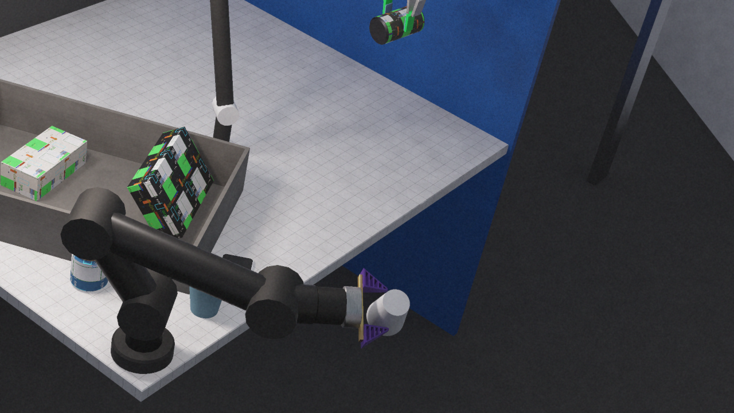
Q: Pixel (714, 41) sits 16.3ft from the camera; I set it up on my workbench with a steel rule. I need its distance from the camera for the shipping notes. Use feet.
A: 16.3ft.
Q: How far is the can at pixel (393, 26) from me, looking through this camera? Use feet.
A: 9.5ft.
